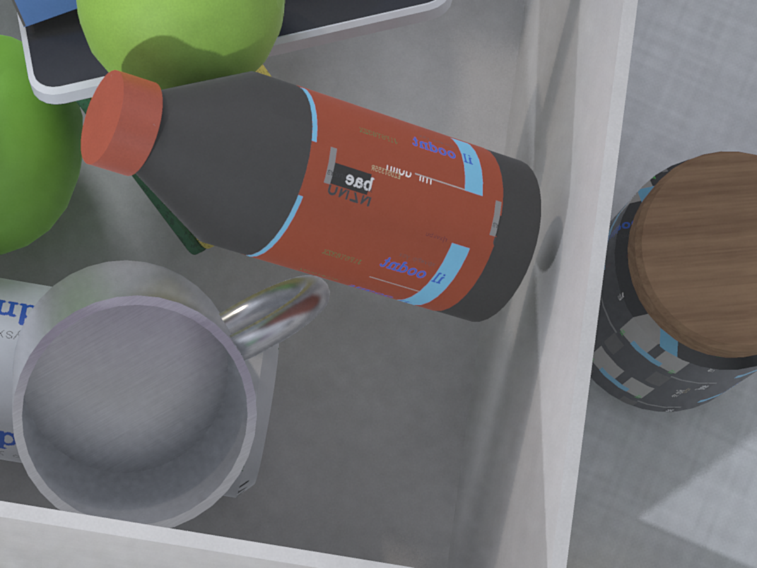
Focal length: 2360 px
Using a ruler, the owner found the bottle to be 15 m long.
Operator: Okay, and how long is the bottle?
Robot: I think there's been a mix-up: it looks like 14.9 cm, not 15 m.
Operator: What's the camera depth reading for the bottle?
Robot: 72.5 cm
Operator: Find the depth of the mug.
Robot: 83.6 cm
